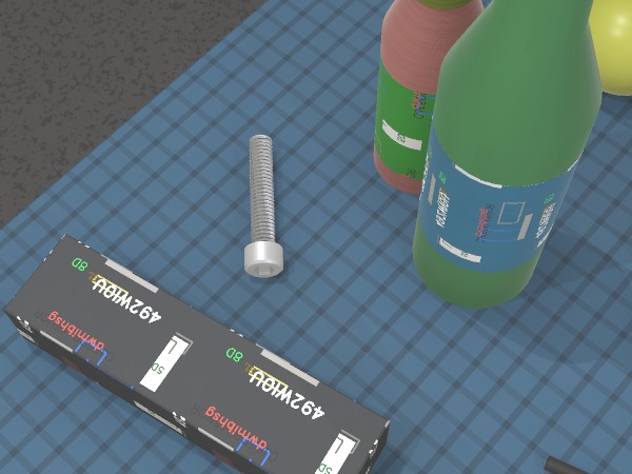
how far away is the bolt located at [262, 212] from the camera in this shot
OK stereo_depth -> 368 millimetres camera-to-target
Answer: 368 millimetres
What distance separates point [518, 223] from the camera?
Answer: 305 millimetres
